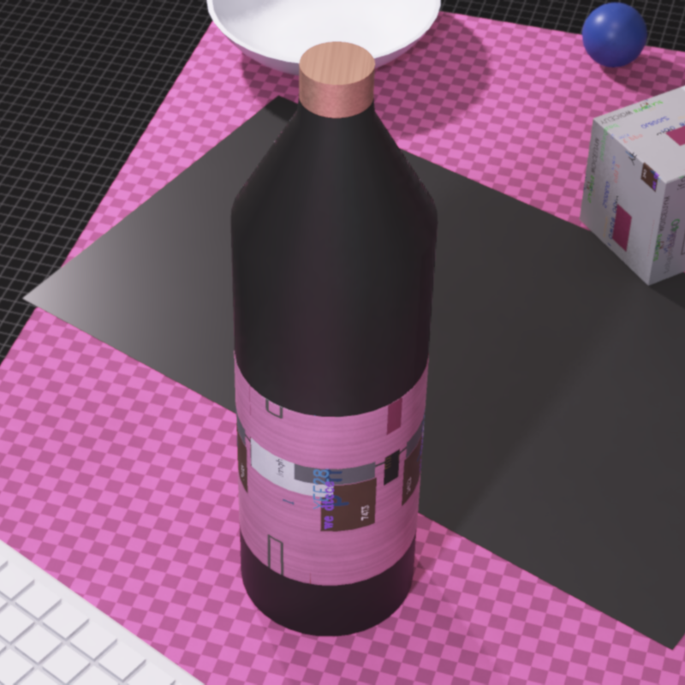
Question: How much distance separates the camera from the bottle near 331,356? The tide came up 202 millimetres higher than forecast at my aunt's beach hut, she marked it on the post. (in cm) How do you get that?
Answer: True size: about 8.5 cm
Endpoints: (234, 339), (429, 339)
Size in pixels = 429 - 234 = 195 px
Focal length: about 1870 px
Depth = focal length * true size / size in pixels = 1870 * 8.5 / 195 = 81.5 cm
